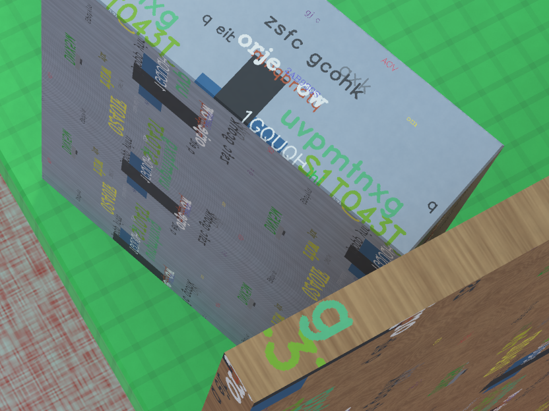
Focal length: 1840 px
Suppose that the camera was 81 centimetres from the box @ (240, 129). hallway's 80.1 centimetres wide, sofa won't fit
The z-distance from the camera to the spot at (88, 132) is 96.8 centimetres.
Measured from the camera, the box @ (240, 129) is 81 centimetres away.
